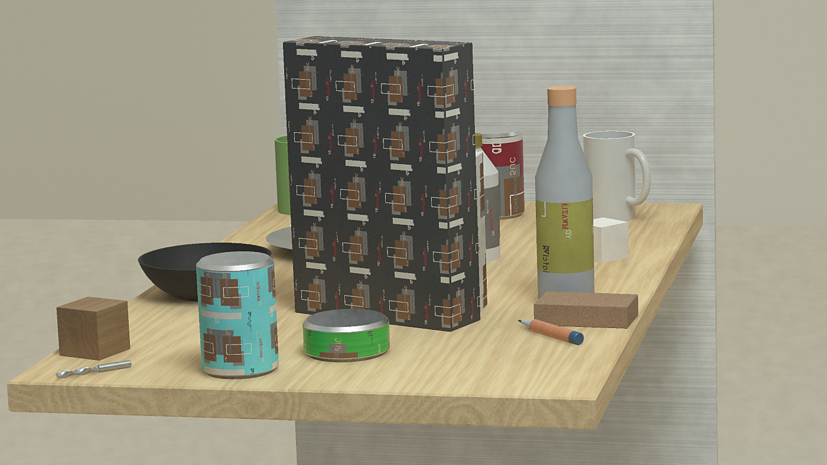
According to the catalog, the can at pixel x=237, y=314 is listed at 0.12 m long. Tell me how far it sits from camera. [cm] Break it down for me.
True size: about 12.0 cm, as given
Edge pixels: (234, 251), (241, 378)
Apparent size = sqrt((241 - 234)^2 + (378 - 251)^2) = 127 px
Focal length: about 2290 px
Depth = focal length * true size / apparent size = 2290 * 12.0 / 127 = 216.4 cm
